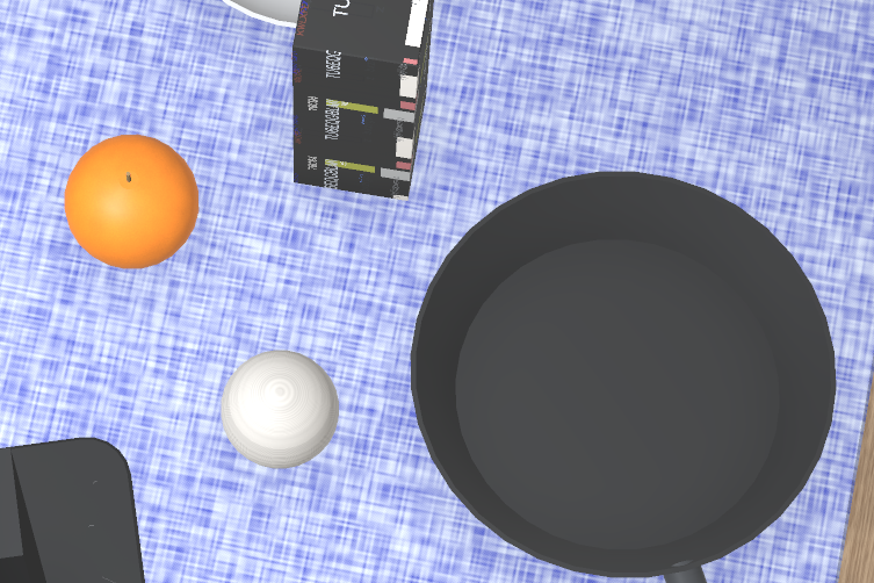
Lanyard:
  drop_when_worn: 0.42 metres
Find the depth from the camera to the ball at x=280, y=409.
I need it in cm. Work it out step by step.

Real span ≈ 6.5 cm
Opposite edges: (238, 450), (321, 367)
Span in the image = √((321 - 238)² + (450 - 367)²) = 117 px
Focal length ≈ 3700 px
Distance from the camera = focal length × real span / span in the image = 3700 × 6.5 / 117 = 205.6 cm
